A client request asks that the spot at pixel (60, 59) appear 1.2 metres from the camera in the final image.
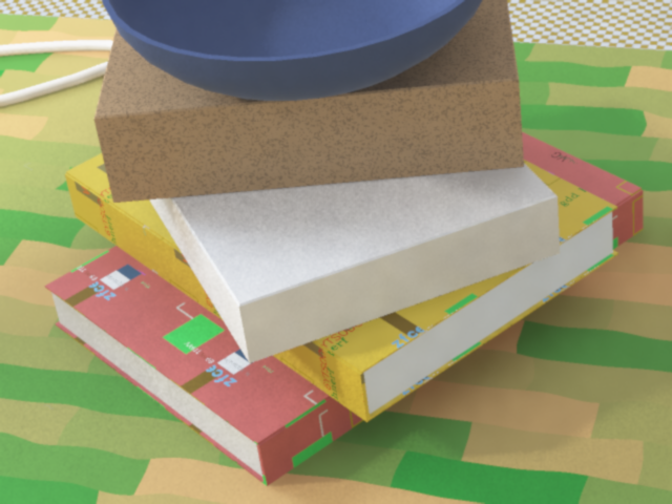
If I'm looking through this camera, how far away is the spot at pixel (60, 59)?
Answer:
Maybe 1.08 metres.
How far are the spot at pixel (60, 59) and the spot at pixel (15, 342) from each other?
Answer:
Estimated: 0.286 metres.
